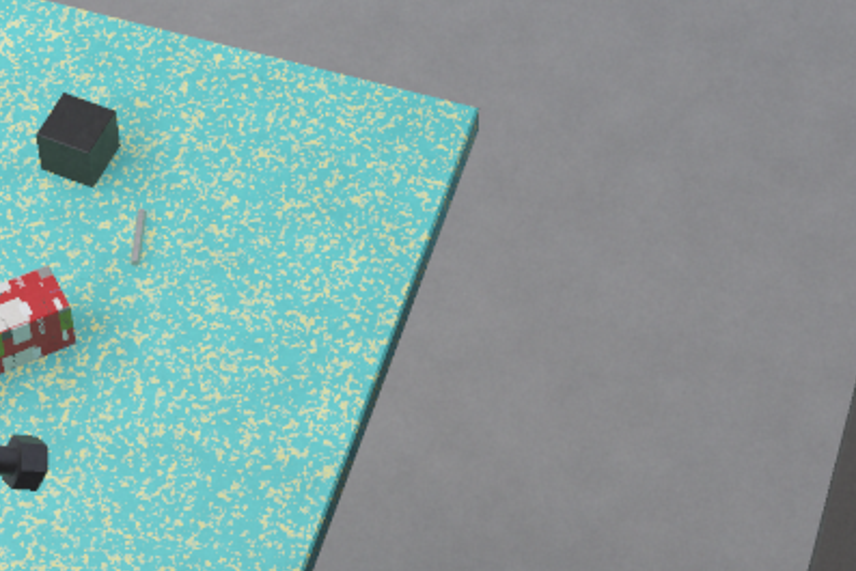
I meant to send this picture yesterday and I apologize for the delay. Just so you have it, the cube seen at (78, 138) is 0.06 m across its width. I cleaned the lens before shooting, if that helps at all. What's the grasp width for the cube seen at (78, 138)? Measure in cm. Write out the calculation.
Real span = 6.0 cm (from the question)
There's nothing to calculate: the width is 6.0 cm.
